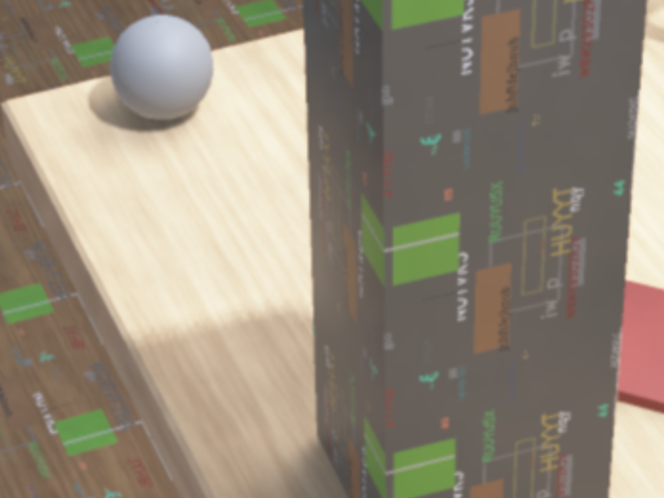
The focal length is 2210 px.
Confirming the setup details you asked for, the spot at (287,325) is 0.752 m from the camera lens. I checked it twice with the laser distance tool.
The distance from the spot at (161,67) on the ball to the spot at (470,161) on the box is 0.27 m.
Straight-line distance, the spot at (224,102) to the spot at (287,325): 0.138 m.
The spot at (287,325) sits 0.752 m from the camera.
